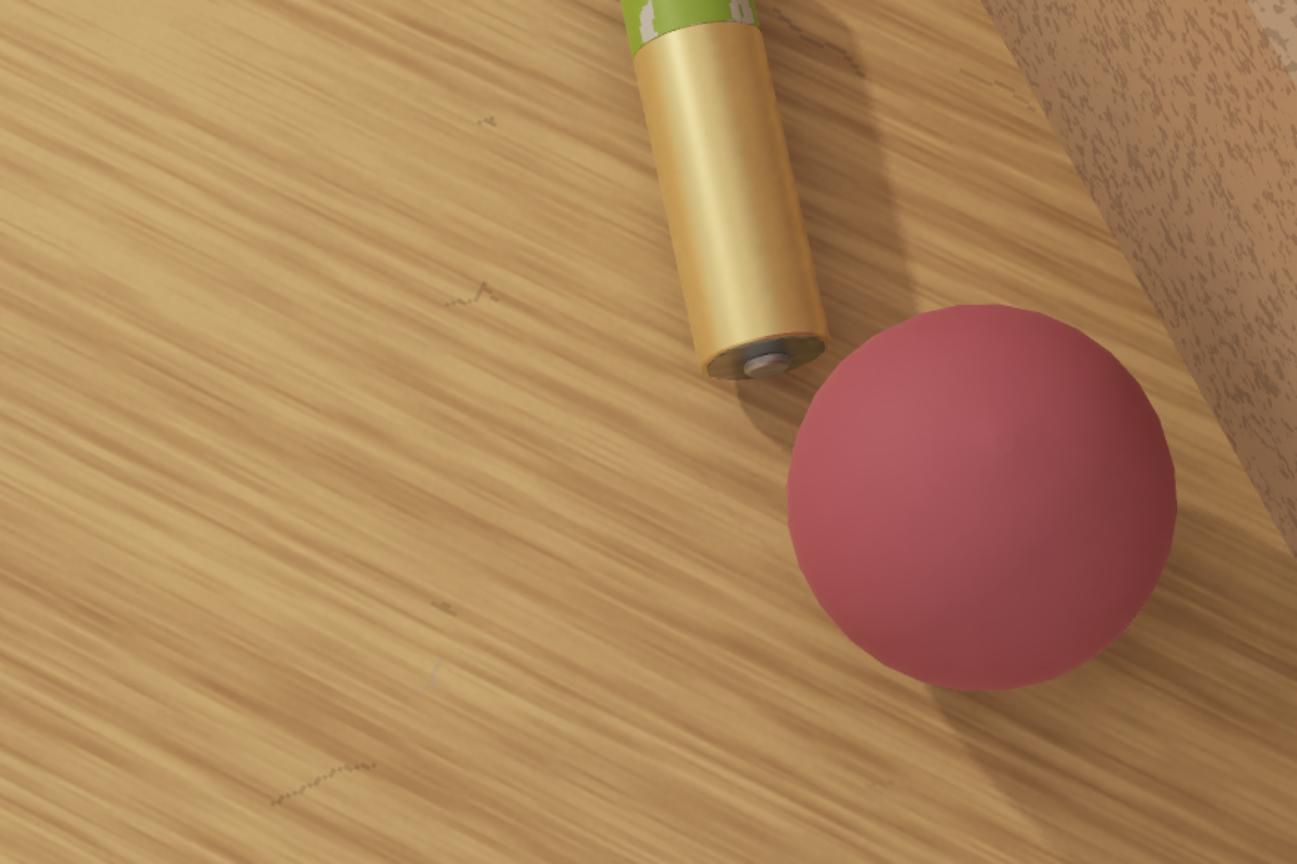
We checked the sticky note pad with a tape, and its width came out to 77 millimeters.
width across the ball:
39 millimeters.
